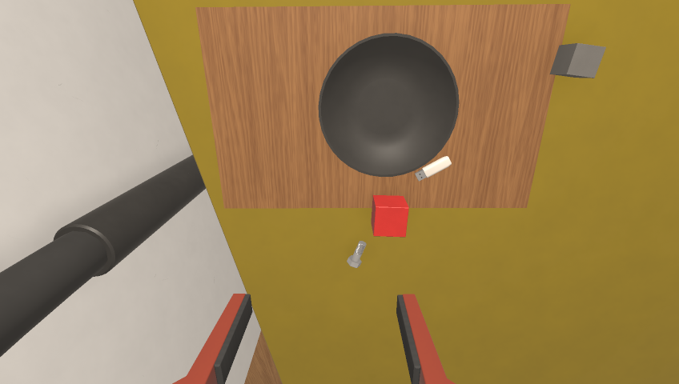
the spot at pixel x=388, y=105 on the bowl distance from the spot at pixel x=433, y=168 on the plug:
10 cm.
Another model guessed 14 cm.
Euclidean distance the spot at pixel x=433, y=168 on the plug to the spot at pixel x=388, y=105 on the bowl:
10 cm.
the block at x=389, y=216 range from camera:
43 cm.
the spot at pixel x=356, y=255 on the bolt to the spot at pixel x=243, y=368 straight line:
72 cm.
